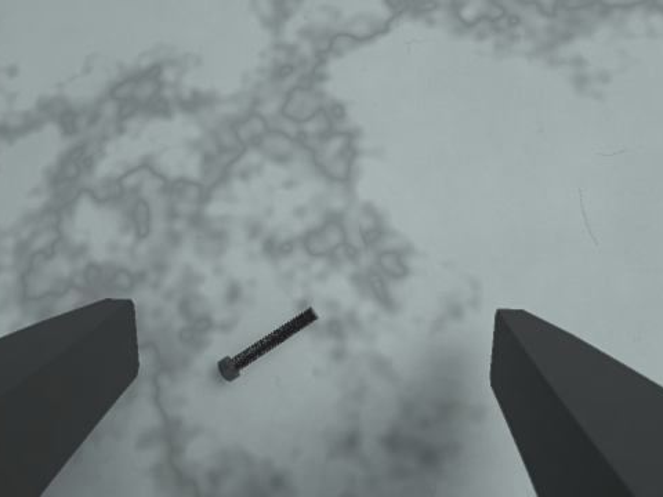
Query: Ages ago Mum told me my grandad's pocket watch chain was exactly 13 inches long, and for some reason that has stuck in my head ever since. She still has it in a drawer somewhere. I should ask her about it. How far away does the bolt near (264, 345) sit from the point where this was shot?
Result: Somewhere near 6 inches.
